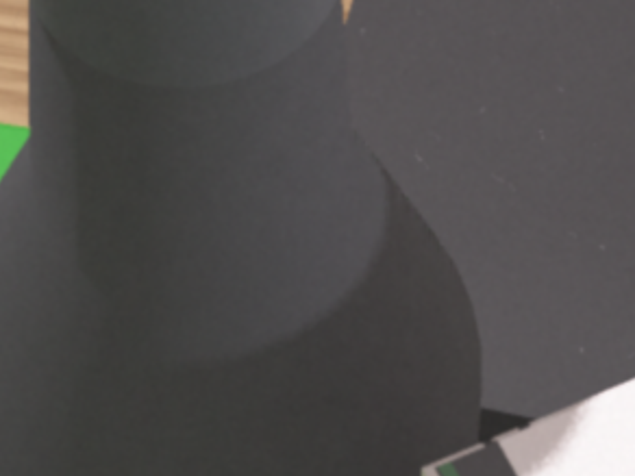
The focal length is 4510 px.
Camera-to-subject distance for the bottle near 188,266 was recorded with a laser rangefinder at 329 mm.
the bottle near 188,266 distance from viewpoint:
329 mm
